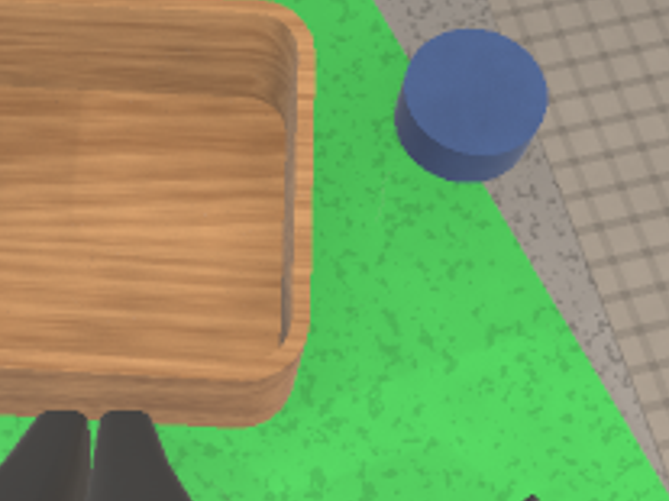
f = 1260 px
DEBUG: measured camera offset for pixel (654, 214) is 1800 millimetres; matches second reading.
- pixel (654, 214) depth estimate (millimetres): 1800
